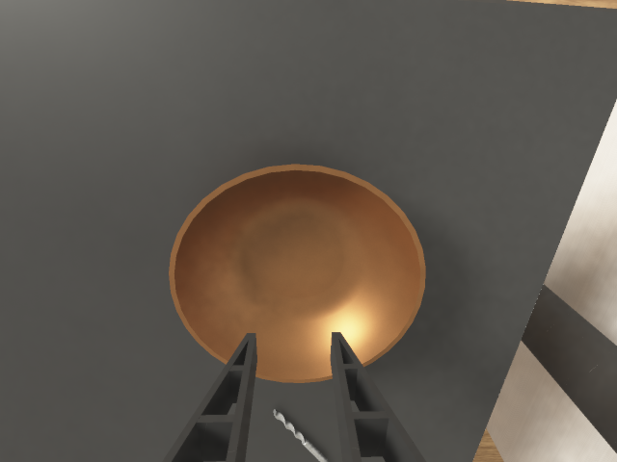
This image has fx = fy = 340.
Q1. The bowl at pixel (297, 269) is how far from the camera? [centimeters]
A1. The depth is 23 cm.

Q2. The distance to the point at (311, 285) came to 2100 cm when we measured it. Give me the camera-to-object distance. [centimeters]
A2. Roughly 23.5 cm. The 2100 cm figure must have the wrong number or unit.

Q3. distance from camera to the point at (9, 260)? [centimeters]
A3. It's about 22.8 cm away.

